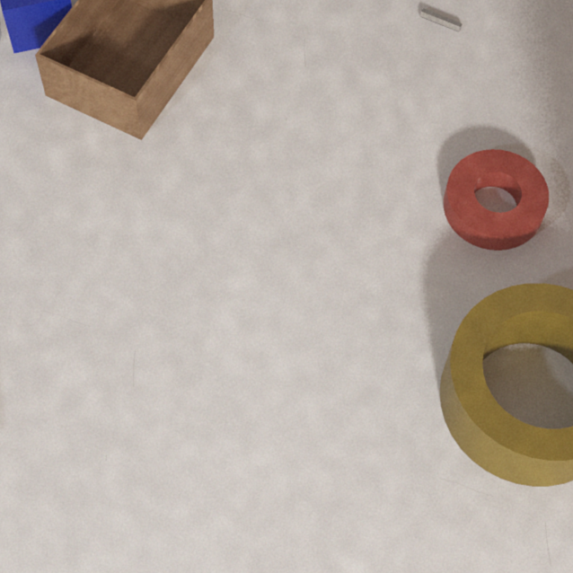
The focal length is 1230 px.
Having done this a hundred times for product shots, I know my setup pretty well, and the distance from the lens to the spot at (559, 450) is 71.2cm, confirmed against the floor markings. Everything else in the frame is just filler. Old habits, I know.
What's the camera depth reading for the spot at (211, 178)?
84.7cm
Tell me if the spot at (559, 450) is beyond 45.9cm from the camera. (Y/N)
Y
